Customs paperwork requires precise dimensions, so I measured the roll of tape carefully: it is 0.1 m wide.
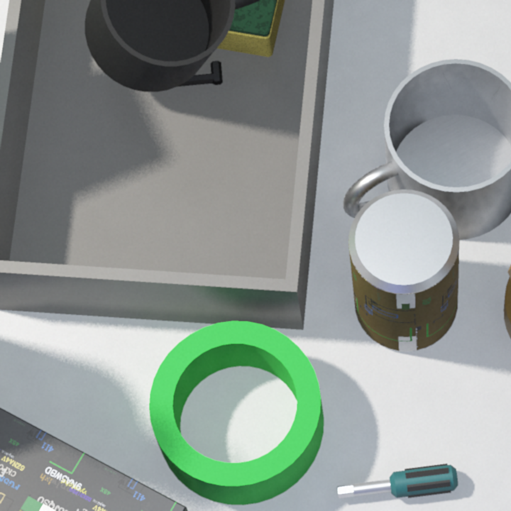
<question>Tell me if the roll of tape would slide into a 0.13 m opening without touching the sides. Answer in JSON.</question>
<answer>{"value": true}</answer>
